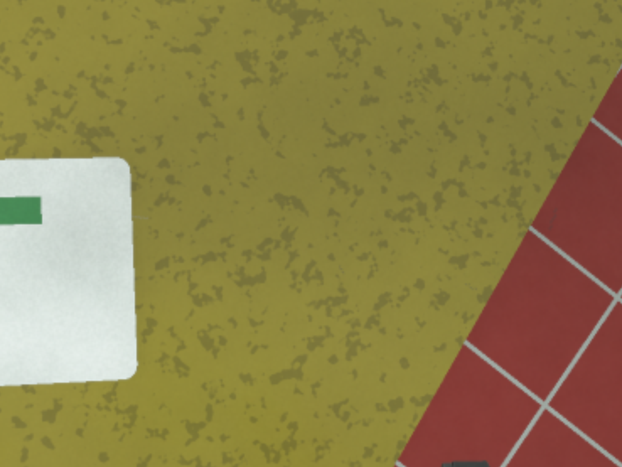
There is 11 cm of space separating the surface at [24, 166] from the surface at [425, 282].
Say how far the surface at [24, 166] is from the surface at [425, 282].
It comes to 11 cm.
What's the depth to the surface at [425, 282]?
21.2 cm.
